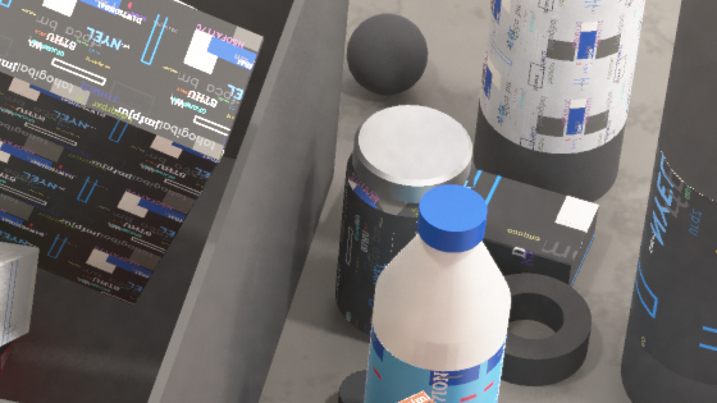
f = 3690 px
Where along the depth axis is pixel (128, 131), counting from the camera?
1.51 m

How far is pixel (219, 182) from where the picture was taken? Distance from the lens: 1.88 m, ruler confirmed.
1.88 m

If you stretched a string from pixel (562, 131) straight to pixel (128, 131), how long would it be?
0.39 m

